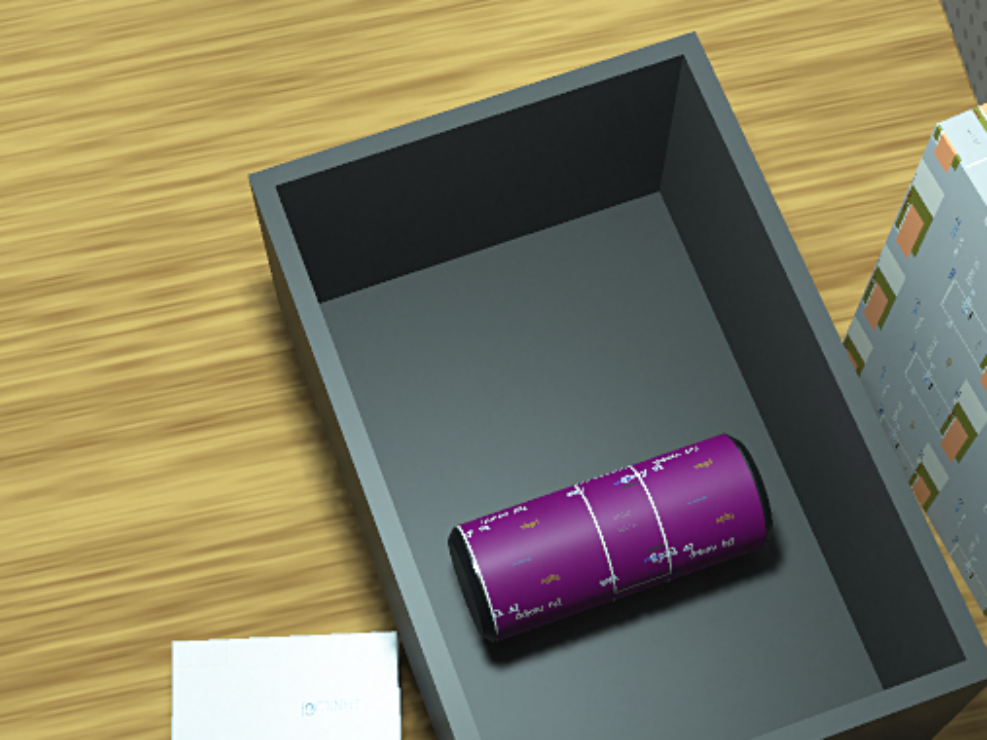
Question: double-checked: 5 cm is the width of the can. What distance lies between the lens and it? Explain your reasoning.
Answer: Physical size ≈ 5.0 cm (from the question)
Edges: (592, 480), (631, 592)
Size in pixels = √((631 − 592)² + (592 − 480)²) = 119 px
Focal length ≈ 1860 px
Distance from the camera = focal length × physical size ÷ size in pixels = 1860 × 5.0 ÷ 119 = 78.2 cm
